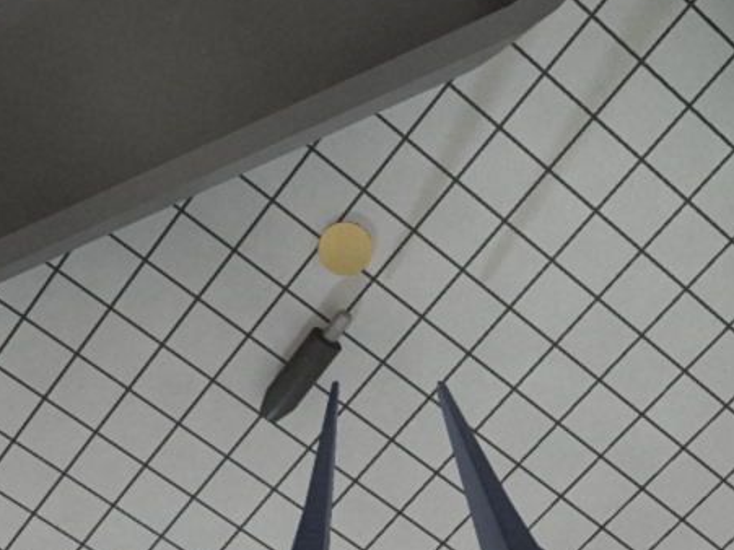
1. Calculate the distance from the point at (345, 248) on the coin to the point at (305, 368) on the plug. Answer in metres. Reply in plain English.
Going straight from the point at (345, 248) on the coin to the point at (305, 368) on the plug covers 0.041 m.
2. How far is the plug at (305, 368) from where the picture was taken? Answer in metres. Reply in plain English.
In camera coordinates, the plug at (305, 368) has a depth of 0.168 m.
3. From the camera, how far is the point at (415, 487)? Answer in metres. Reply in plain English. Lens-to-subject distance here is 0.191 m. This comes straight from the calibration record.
Relative to the camera, the point at (415, 487) sits at a depth of 0.191 m.
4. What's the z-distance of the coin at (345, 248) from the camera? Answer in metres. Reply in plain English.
The range from the camera to the coin at (345, 248) is 0.168 m.
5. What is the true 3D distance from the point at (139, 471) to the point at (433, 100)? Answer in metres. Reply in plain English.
The 3D distance between the point at (139, 471) and the point at (433, 100) comes to 0.165 m.
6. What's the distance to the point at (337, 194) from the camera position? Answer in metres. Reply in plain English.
The z-distance from the camera to the point at (337, 194) is 0.167 m.
